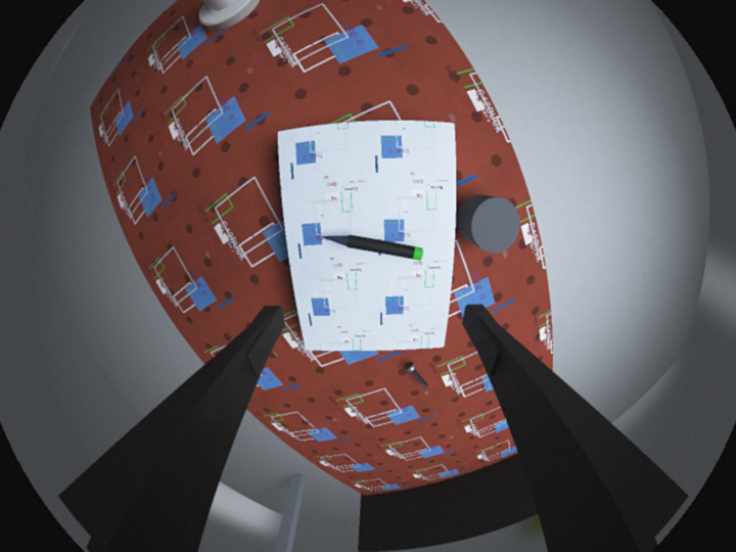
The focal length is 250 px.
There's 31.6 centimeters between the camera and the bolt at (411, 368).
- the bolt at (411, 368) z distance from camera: 31.6 centimeters
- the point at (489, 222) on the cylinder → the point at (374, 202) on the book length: 11.2 centimeters
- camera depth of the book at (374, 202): 22.1 centimeters
